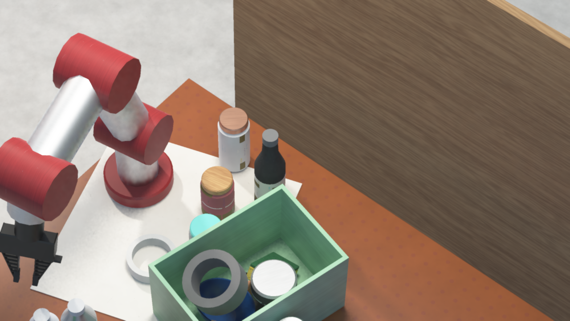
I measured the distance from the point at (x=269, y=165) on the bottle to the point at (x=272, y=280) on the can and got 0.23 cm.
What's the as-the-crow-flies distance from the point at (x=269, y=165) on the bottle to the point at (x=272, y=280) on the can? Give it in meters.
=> That 0.23 cm doesn't fit this picture. I'd estimate 0.23 m.
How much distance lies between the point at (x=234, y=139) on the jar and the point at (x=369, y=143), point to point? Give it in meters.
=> 0.37 m
